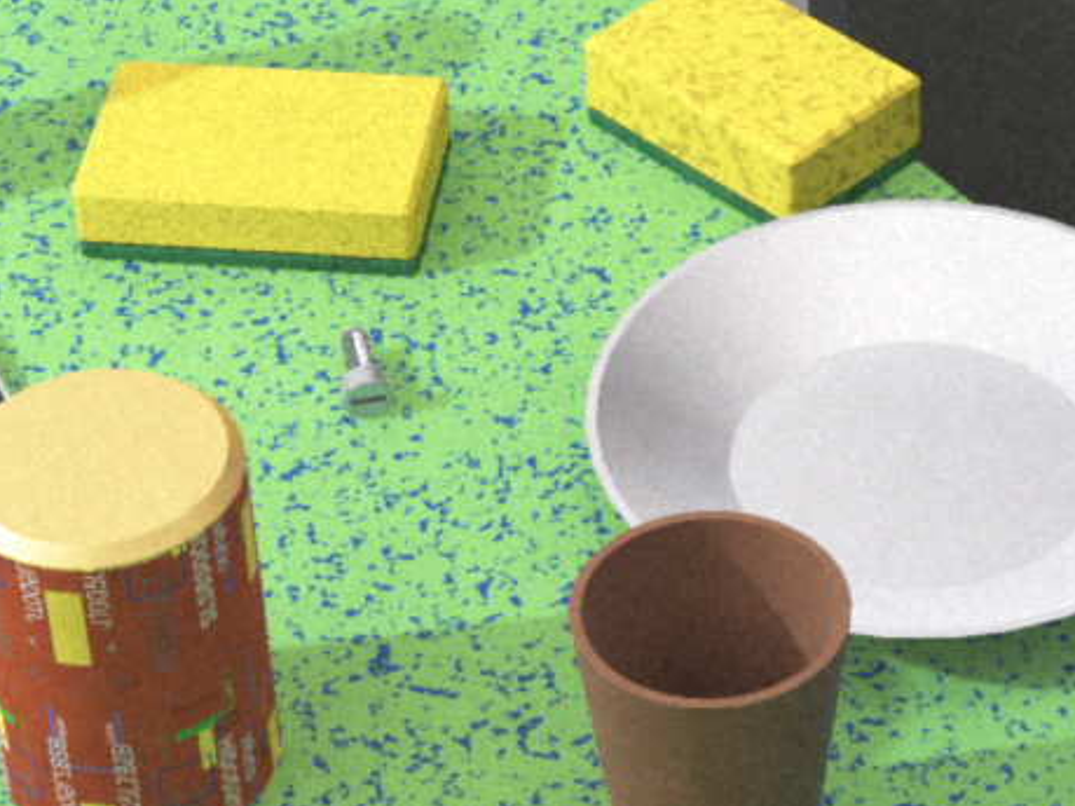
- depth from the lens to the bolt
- 1215mm
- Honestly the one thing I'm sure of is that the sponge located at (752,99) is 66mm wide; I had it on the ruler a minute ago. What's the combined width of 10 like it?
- 660mm
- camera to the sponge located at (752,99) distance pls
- 1291mm
